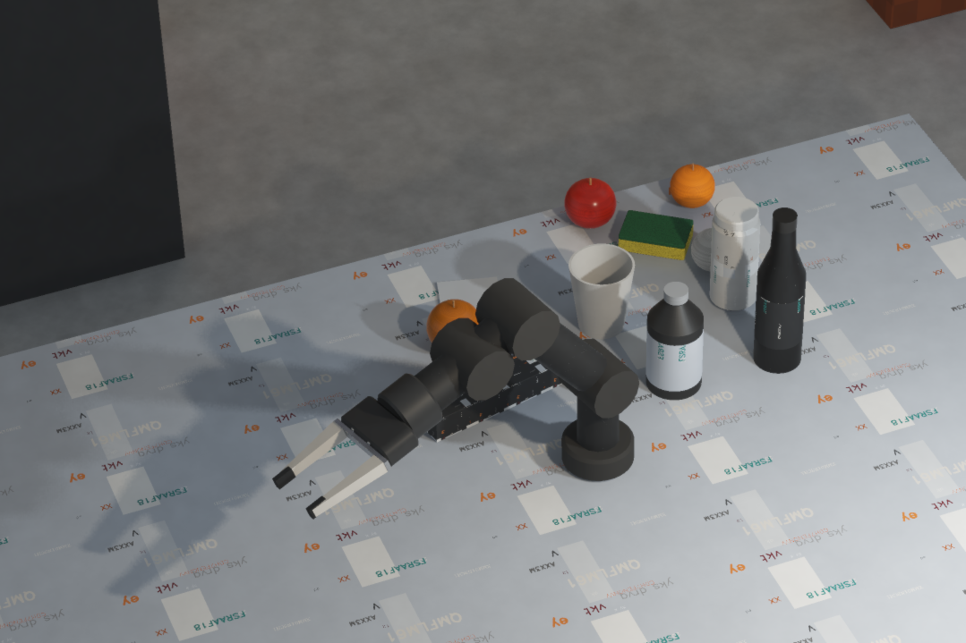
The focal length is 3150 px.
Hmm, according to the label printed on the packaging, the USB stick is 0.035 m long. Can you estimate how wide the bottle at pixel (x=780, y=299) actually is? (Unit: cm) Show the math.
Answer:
Depth ≈ 386.5 cm
Opposite edges: (757, 289), (805, 292)
Size in the image = sqrt((805 - 757)^2 + (292 - 289)^2) = 48 px
Actual size = depth * size in the image / focal length = 386.5 * 48 / 3150 = 5.9 cm
